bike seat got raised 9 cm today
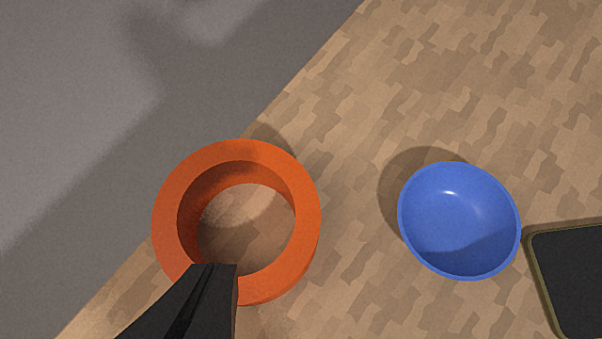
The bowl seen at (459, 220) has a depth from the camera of 28 cm.
